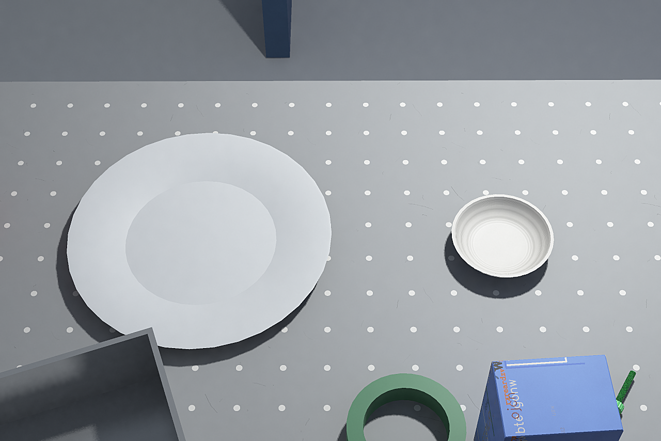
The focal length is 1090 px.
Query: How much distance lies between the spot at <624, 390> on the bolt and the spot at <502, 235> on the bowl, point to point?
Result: ~20 cm.
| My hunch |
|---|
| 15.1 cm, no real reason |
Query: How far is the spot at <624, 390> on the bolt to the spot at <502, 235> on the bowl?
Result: ~20 cm.
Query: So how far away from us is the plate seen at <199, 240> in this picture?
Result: ~109.7 cm.
